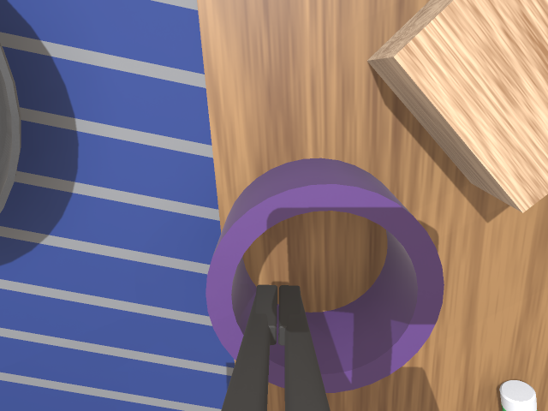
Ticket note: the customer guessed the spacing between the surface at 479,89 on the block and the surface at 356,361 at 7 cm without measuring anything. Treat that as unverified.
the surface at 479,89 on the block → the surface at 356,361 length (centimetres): 12
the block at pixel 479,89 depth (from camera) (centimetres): 14
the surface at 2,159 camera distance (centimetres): 18
